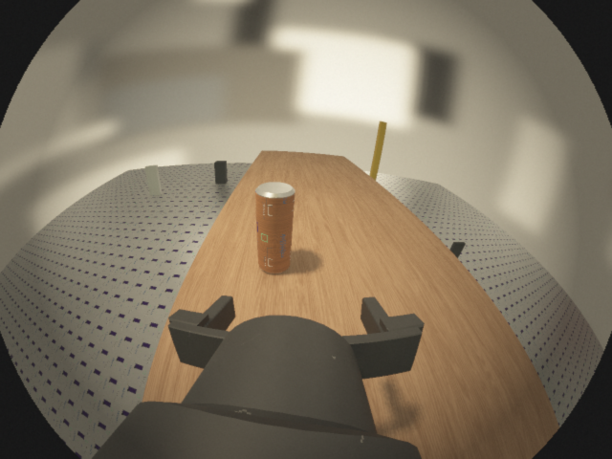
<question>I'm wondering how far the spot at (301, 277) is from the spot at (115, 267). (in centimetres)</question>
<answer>About 191.3 cm.</answer>
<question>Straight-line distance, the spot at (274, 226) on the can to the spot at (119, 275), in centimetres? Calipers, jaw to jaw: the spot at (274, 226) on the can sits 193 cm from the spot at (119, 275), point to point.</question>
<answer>It comes to 193 cm.</answer>
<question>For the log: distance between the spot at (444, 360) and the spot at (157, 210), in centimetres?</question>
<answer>309.6 cm</answer>
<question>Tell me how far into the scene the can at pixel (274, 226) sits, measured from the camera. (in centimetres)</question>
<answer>28 cm from the camera.</answer>
